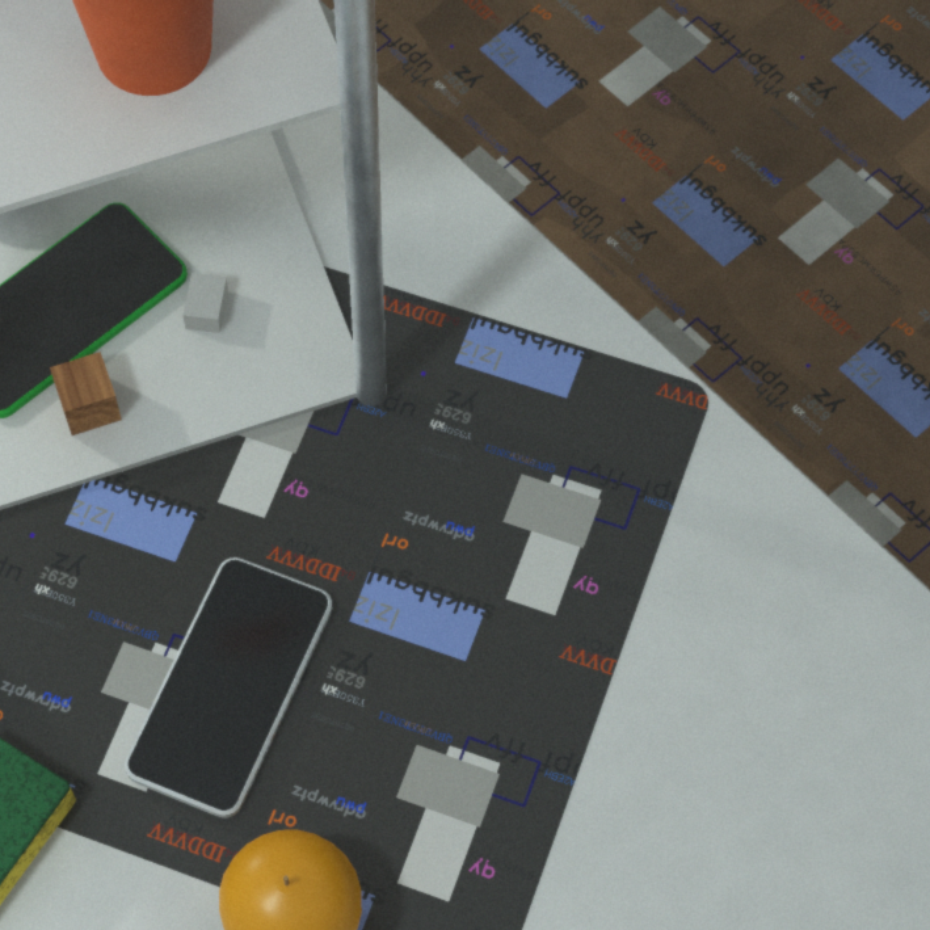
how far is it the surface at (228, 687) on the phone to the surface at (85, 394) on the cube 0.6 ft.
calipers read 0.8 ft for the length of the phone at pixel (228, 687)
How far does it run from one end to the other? 0.8 ft.
